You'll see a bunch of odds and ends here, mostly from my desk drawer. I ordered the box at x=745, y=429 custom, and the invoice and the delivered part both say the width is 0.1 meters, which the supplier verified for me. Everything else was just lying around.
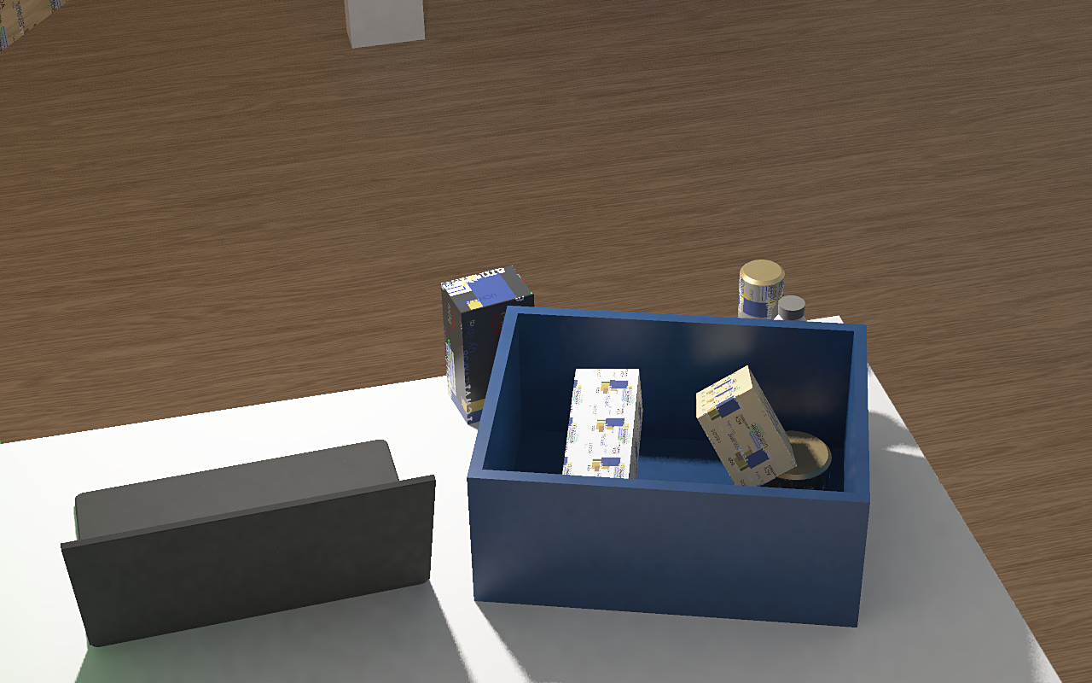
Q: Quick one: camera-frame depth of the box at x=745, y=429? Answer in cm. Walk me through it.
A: Physical size = 10.0 cm, as given
Edges: (714, 448), (774, 414)
Size in the image = √((774 - 714)² + (448 - 414)²) = 69 px
Focal length ≈ 1940 px
Depth = focal length · physical size / size in the image = 1940 · 10.0 / 69 = 281.2 cm
